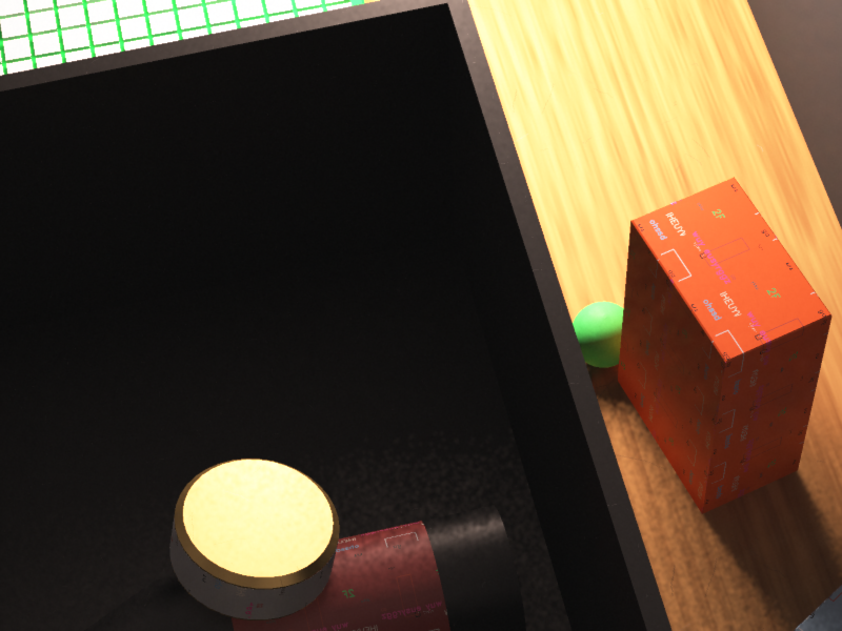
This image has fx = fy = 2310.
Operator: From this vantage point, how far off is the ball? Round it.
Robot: It's 133 cm away.
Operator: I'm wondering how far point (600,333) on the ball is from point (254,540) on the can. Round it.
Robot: It's about 27 cm.
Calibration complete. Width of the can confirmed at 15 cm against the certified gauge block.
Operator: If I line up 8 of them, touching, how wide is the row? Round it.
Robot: Going by the figure you gave, it's 120 cm.
